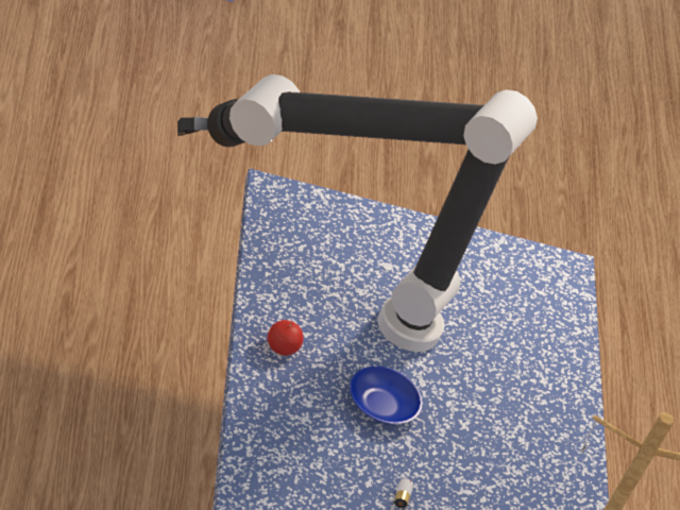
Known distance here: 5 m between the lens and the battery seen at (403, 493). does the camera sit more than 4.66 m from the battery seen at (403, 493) Yes.
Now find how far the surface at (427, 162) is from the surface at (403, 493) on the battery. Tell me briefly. I get 2.21 m.
